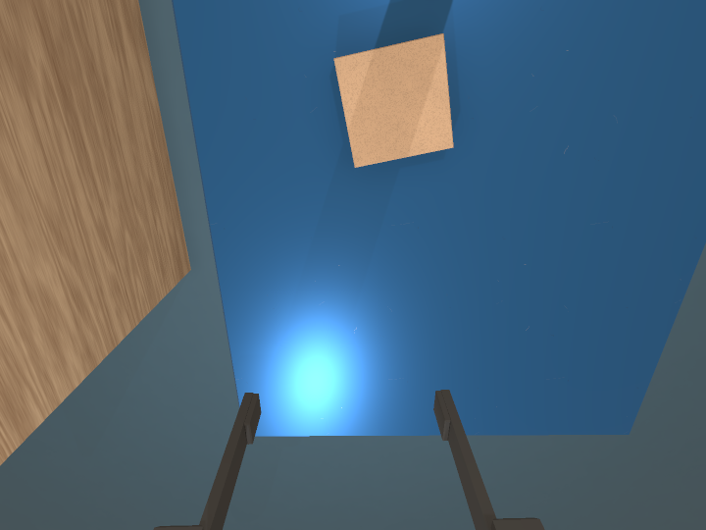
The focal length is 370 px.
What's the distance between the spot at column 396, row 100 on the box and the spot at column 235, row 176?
Going straight from the spot at column 396, row 100 on the box to the spot at column 235, row 176 covers 174 millimetres.

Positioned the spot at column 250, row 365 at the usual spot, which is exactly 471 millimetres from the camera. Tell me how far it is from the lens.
The range from the camera to the spot at column 250, row 365 is 471 millimetres.

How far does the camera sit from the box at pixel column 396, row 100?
The camera depth at the box at pixel column 396, row 100 is 327 millimetres.

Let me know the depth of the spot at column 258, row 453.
The spot at column 258, row 453 sits 1374 millimetres from the camera.

